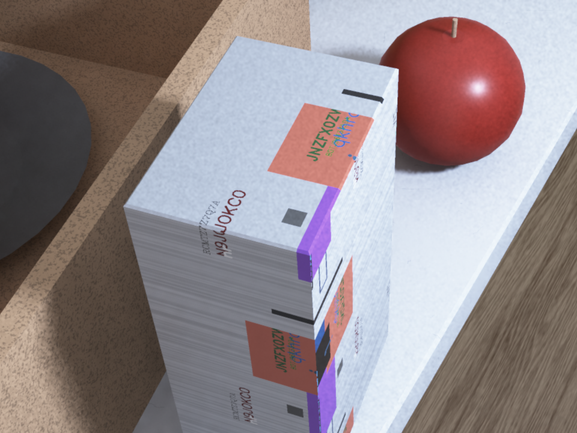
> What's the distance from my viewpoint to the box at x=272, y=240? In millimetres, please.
287
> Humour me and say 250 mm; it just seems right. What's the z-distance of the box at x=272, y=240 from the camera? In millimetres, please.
287
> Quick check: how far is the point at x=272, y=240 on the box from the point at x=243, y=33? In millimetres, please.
175
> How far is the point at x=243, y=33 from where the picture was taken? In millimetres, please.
438
